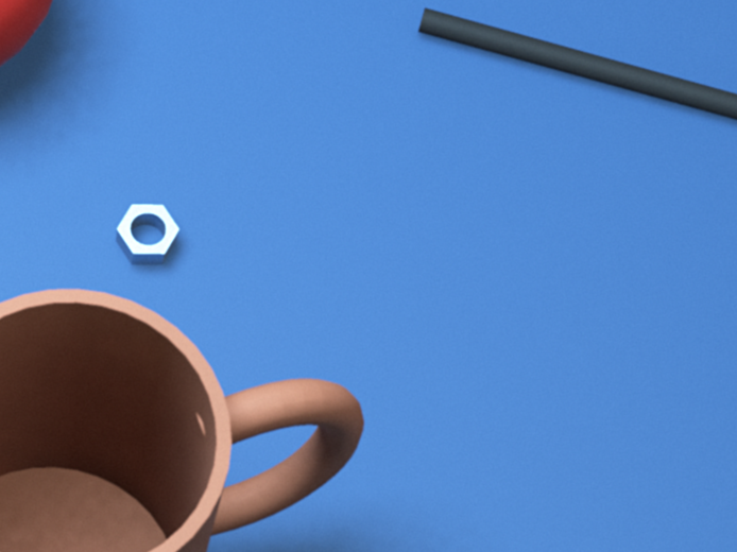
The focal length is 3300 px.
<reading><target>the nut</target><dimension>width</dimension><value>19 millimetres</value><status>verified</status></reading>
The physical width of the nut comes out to 19 millimetres.
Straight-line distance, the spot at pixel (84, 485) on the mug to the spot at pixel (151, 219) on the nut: 95 millimetres.
